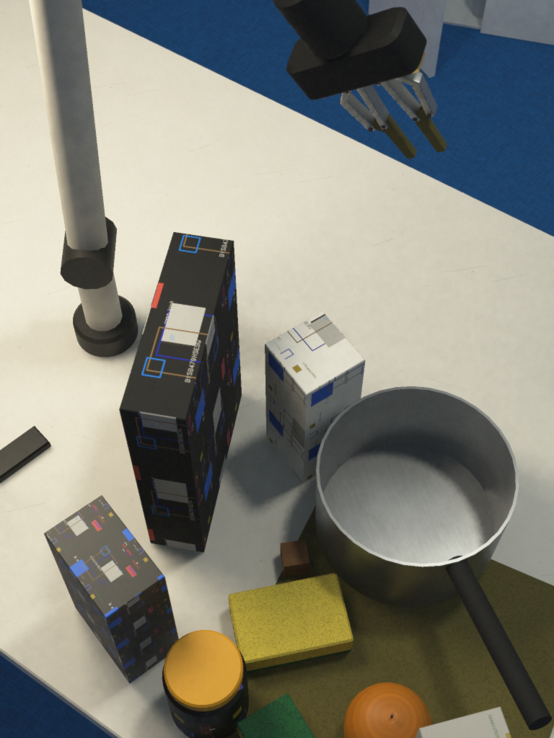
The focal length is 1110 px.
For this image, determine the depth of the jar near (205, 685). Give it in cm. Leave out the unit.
98.6

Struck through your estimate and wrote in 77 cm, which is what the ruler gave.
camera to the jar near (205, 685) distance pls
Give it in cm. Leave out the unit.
77

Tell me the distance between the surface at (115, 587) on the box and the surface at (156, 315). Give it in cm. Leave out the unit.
19

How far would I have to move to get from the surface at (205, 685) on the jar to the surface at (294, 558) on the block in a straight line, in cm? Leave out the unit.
15.4

